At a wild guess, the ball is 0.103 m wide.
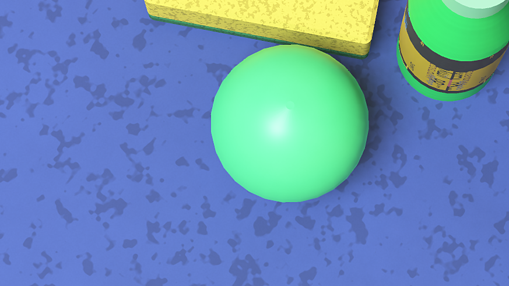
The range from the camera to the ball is 0.602 m.
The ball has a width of 0.063 m.
